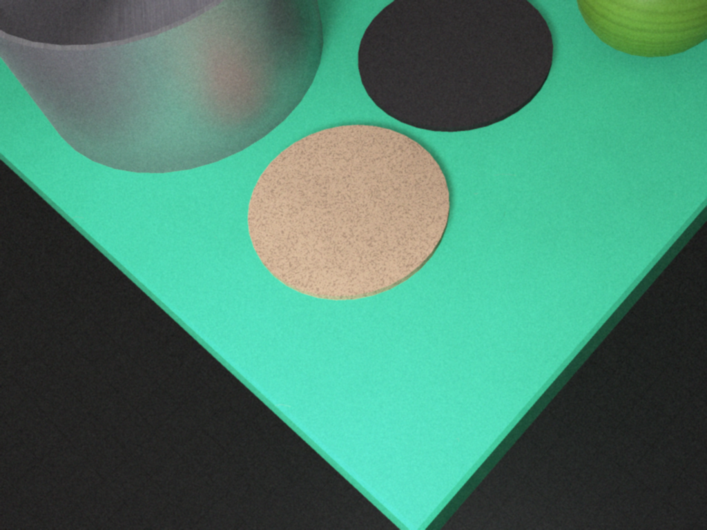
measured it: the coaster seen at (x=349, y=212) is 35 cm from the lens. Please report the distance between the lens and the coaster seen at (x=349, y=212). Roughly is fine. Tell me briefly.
No need to estimate: it's 35 cm.
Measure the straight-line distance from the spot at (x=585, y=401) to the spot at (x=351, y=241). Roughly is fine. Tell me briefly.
Straight line: 74 cm.
